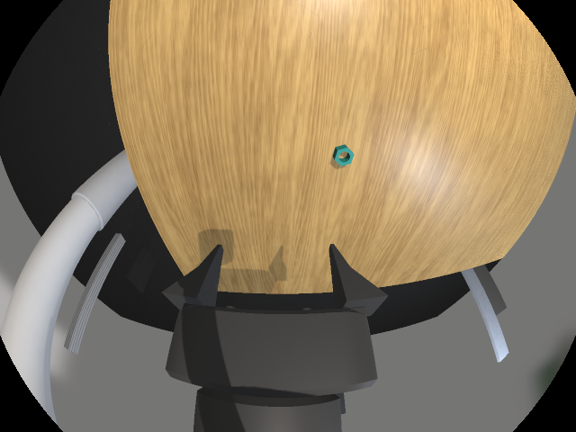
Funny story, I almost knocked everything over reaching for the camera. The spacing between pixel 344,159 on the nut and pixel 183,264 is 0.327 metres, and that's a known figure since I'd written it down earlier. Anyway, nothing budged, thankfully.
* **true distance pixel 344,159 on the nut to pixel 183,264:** 0.327 metres
